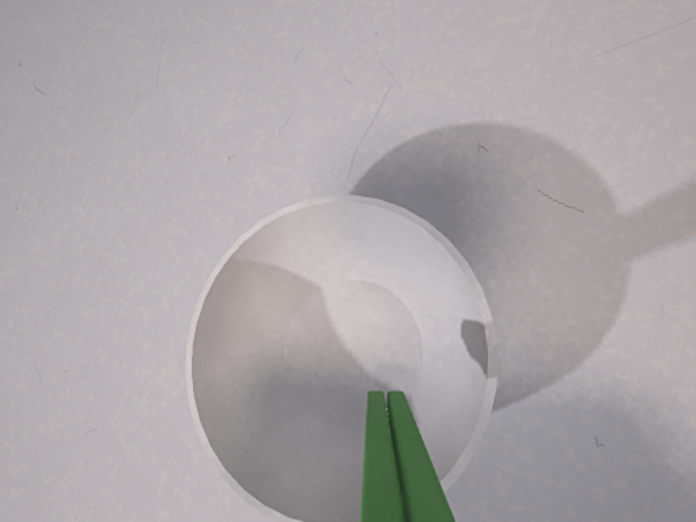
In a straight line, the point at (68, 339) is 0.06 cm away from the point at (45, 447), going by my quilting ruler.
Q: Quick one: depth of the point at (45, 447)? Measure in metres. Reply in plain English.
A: 0.229 m.
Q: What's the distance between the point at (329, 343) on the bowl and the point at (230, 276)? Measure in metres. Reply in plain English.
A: Estimated: 0.054 m.
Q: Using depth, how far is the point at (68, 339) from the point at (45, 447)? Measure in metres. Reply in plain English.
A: It looks closer to 0.06 m, so I'd double-check that 0.06 cm.
